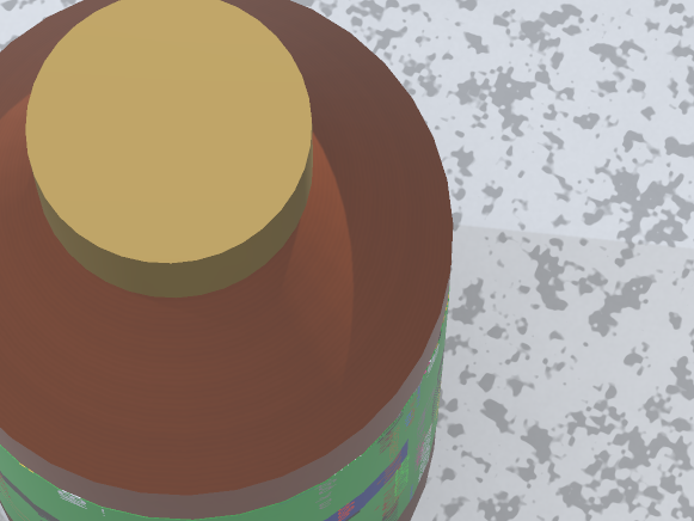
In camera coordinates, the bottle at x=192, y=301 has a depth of 40.2 centimeters.
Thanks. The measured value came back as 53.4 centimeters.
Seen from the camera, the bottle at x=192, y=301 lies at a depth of 53.4 centimeters.
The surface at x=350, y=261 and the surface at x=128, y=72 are 4.8 centimeters apart.
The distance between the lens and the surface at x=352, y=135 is 55.2 centimeters.
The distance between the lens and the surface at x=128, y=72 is 52.2 centimeters.
